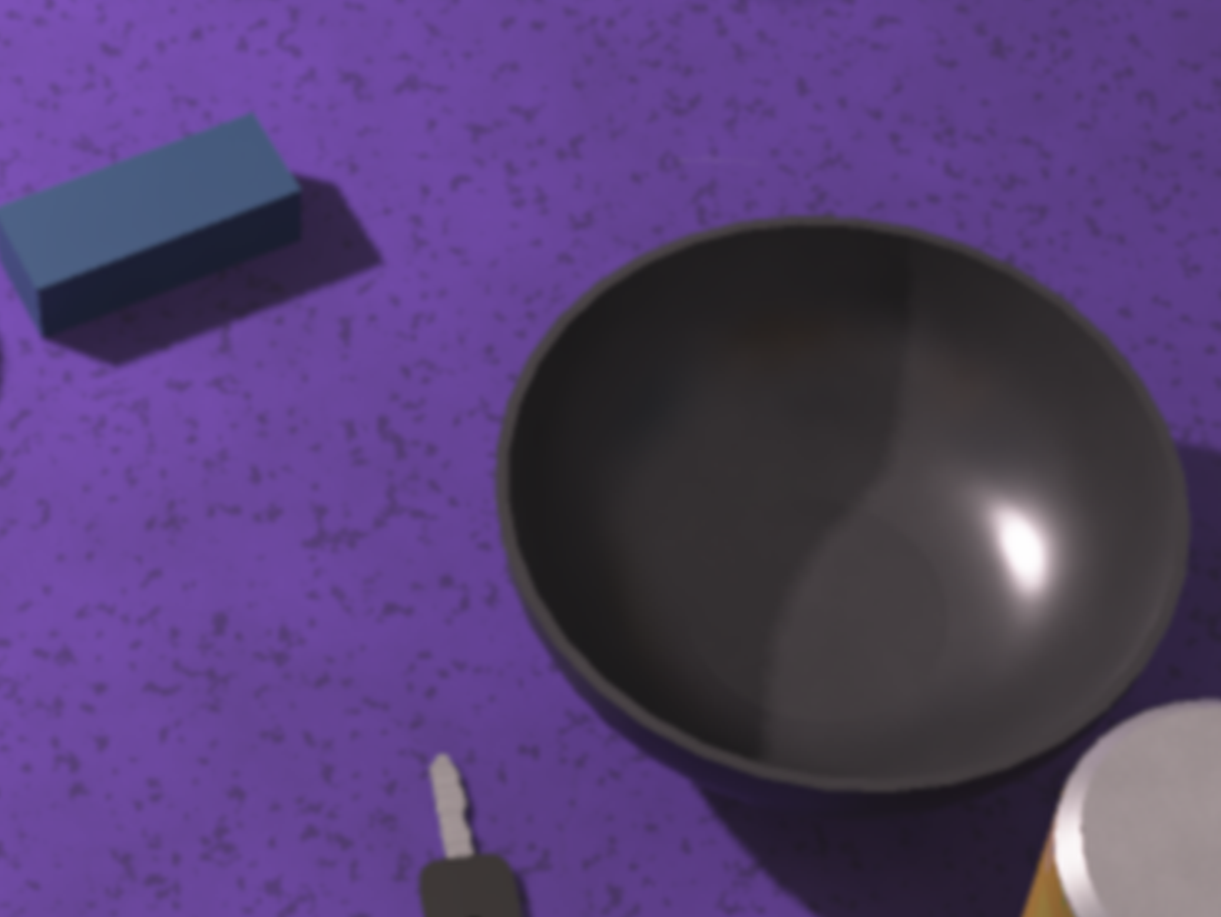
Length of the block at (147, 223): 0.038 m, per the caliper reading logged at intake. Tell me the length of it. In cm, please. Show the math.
Actual size: about 3.8 cm (given)
So the length is 3.8 cm.
